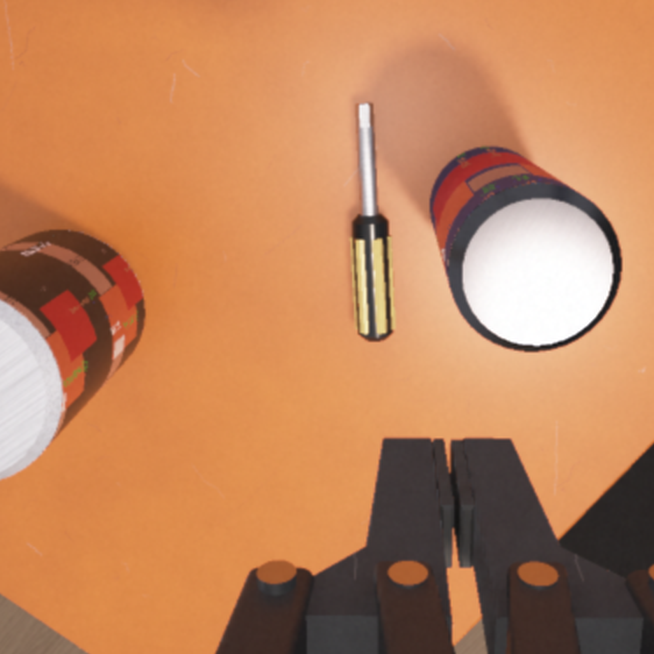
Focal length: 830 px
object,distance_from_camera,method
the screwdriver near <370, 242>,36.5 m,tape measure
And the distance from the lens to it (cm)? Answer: 36.5 m can't be right. It looks like about 36.5 cm.
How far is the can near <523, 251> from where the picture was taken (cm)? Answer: 24.4 cm
